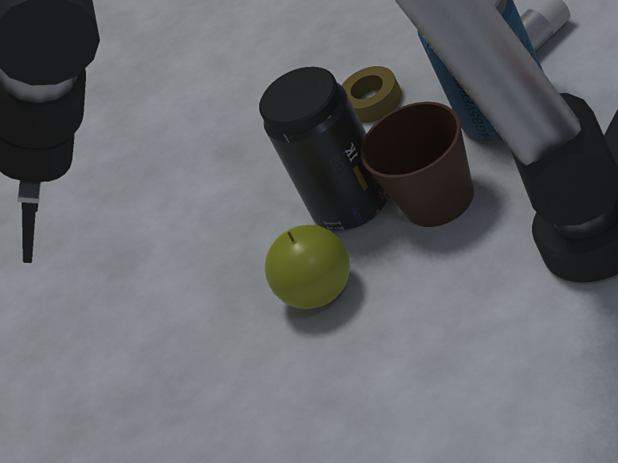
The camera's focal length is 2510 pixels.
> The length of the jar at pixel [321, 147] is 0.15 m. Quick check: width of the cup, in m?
Approximately 0.11 m
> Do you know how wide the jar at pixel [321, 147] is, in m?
Approximately 0.08 m
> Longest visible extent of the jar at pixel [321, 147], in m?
0.15 m
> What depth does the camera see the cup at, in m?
Approximately 2.22 m
